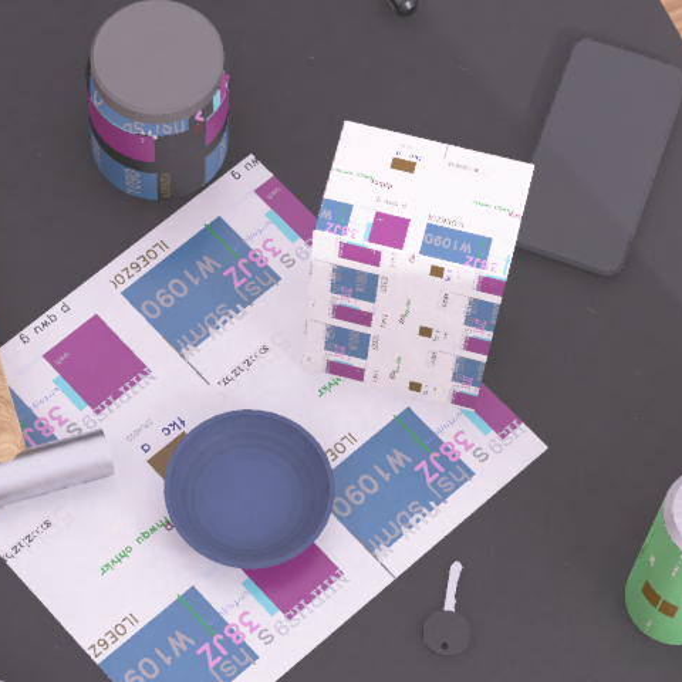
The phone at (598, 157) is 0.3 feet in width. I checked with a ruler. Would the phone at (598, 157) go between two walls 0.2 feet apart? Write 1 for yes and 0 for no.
0
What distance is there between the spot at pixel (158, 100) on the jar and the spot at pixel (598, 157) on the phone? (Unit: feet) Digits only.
1.2
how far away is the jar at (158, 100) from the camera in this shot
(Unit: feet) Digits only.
5.9
